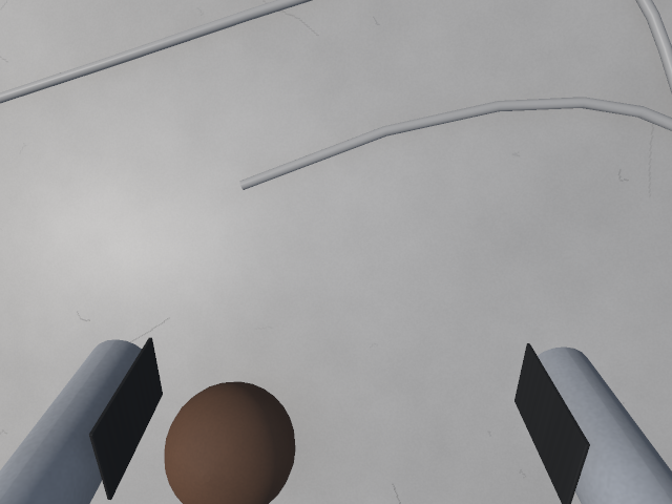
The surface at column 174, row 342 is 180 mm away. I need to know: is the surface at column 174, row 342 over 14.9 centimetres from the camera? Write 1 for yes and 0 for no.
1
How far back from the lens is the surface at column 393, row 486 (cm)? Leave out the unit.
17
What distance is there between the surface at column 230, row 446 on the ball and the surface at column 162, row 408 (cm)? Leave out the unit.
5.7
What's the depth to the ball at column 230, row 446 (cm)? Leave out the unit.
13.7
